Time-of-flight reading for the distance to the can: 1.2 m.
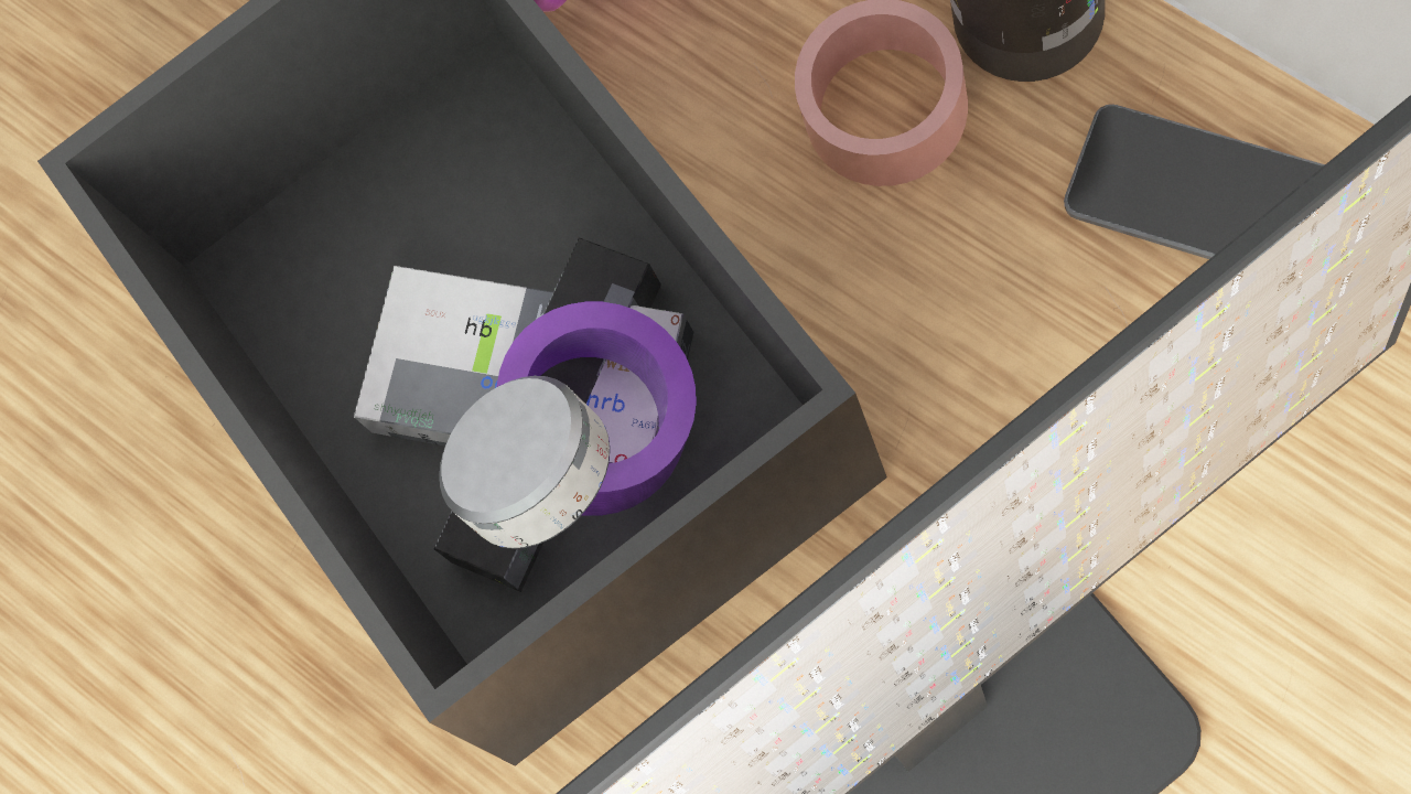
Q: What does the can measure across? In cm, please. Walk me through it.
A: Distance from the camera ≈ 120.0 cm (your figure)
Edges: (465, 521), (583, 403)
Span in the image = √((583 - 465)² + (521 - 403)²) = 167 px
Focal length ≈ 2300 px
Actual span = distance from the camera × span in the image / focal length = 120.0 × 167 / 2300 = 8.7 cm
